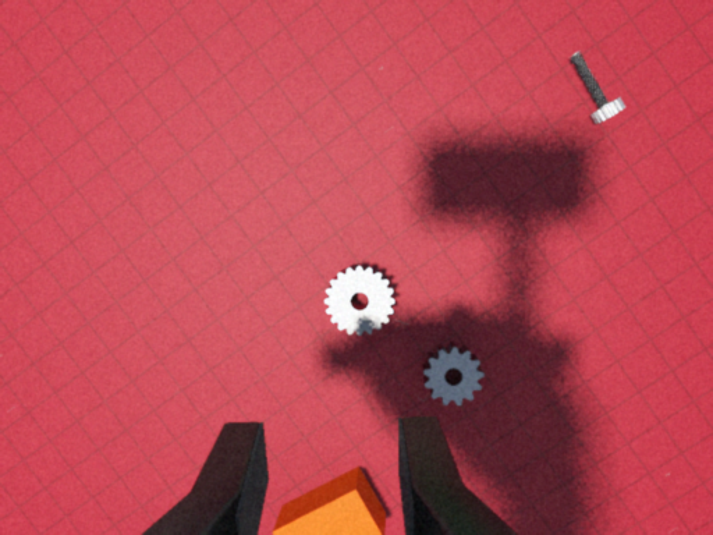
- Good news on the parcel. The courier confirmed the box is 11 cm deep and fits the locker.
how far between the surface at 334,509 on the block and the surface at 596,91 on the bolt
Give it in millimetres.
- 231 millimetres
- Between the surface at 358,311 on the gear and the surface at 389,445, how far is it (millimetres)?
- 77 millimetres
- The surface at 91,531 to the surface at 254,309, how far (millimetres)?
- 152 millimetres
